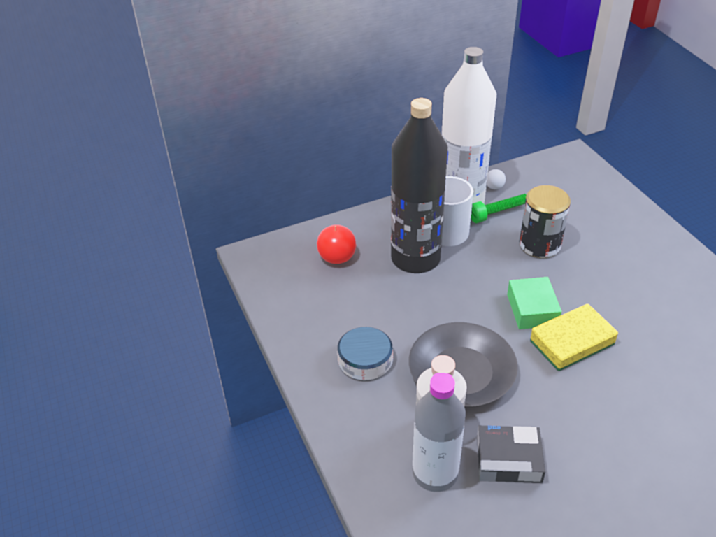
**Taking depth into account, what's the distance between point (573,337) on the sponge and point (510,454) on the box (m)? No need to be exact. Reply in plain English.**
My estimate is 0.24 m.

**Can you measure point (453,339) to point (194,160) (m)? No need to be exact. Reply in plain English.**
0.72 m

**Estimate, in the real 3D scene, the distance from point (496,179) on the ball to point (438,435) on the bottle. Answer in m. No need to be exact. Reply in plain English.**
Just about 0.67 m.

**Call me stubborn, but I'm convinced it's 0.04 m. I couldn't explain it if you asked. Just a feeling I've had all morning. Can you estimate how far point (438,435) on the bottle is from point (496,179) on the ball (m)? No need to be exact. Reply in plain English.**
Estimated: 0.67 m.

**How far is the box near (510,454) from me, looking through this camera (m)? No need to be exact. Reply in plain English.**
Depth: 1.05 m.

